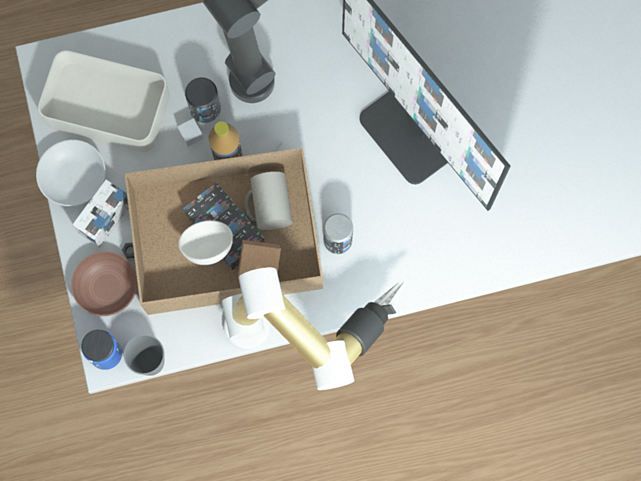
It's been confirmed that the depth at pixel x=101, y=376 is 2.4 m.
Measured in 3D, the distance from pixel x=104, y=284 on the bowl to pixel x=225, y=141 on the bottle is 0.36 m.
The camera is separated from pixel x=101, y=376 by 2.4 m.
